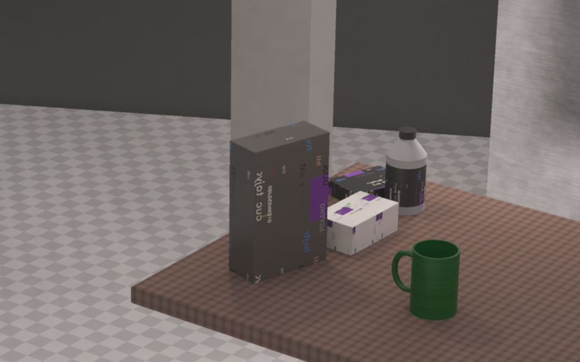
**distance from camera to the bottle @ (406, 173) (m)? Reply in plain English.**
Looks like 3.34 m.

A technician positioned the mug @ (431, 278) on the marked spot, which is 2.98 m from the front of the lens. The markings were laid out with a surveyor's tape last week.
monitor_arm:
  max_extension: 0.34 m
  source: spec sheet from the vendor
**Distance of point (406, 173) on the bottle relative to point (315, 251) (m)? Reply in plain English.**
0.26 m

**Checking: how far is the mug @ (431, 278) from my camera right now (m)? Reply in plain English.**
The stated value is 2.98 m.

